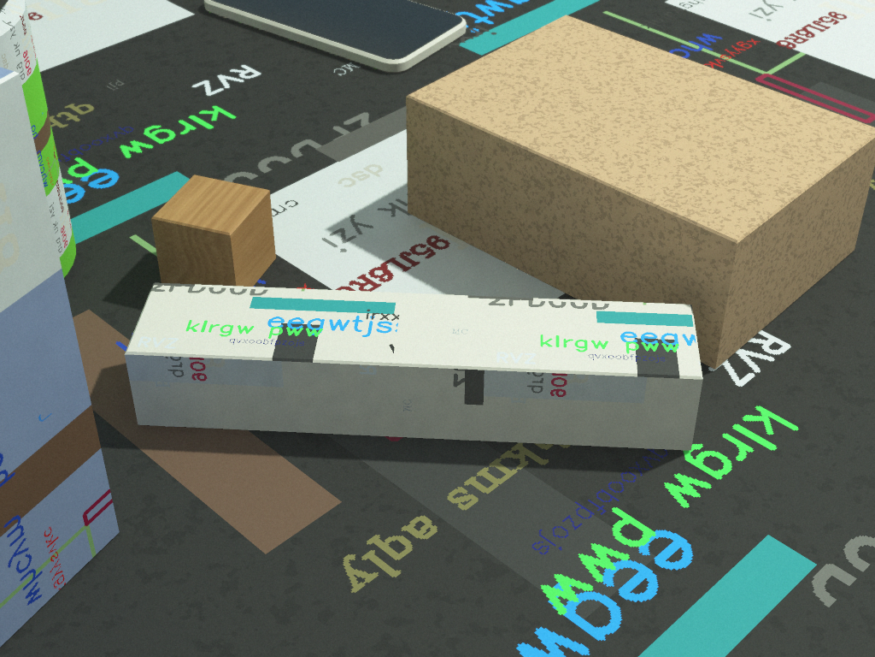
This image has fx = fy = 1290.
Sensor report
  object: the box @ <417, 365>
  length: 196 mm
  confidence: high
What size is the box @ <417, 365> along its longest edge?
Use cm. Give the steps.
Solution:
Physical size = 19.6 cm (your figure)
There's nothing to calculate: the length is 19.6 cm.
